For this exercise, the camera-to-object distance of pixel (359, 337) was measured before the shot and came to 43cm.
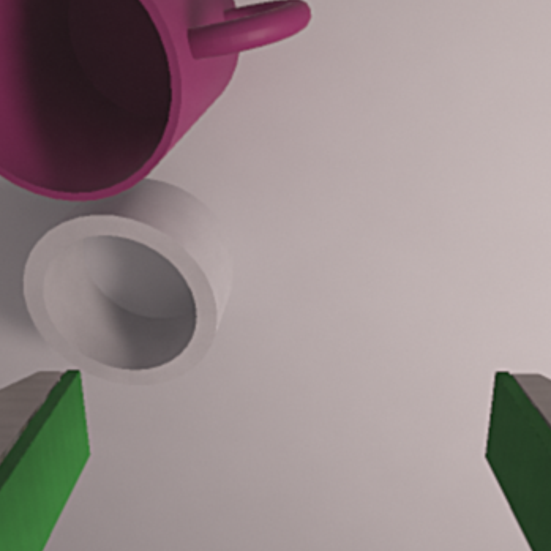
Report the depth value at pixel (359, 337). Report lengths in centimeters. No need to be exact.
43cm
